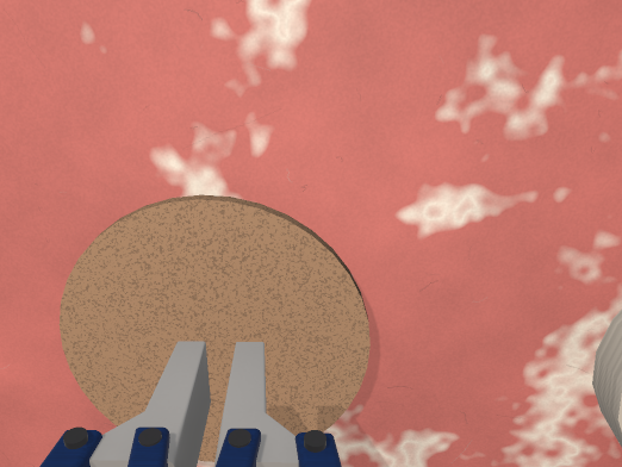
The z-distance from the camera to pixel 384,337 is 17cm.
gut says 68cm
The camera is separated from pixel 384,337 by 17cm.
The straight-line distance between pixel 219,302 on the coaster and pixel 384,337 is 5cm.
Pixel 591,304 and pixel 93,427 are 17cm apart.
